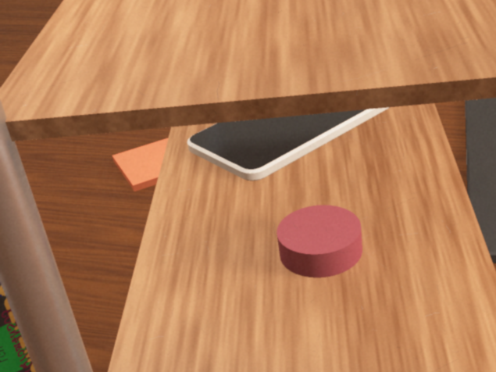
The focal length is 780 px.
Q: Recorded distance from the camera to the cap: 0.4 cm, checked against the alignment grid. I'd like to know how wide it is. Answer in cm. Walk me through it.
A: 0.4 cm can't be right, so I'll go by the picture.
Distance ≈ 40.4 cm
Endpoints: (278, 245), (361, 237)
Apparent size = sqrt((361 - 278)^2 + (245 - 237)^2) = 83 px
Physical size = distance * apparent size / focal length = 40.4 * 83 / 780 = 4.3 cm
